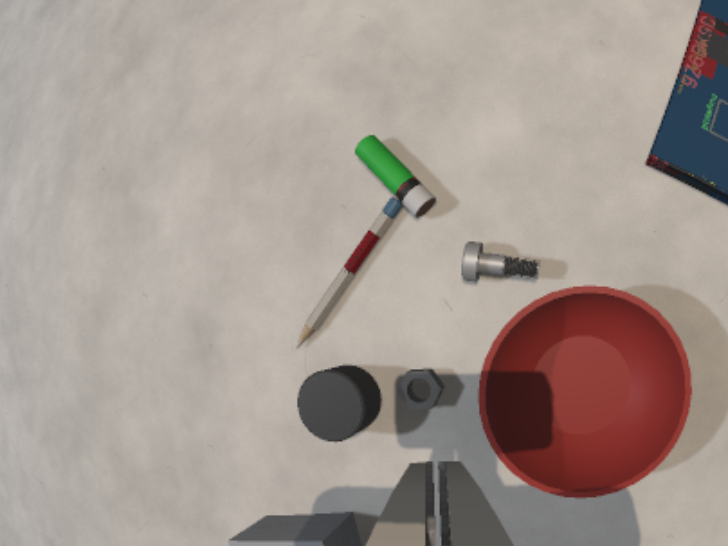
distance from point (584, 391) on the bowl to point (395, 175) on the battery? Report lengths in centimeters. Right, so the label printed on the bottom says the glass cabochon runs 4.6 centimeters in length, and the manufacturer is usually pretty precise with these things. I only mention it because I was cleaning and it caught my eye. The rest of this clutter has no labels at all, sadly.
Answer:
Straight line: 14.2 centimeters.
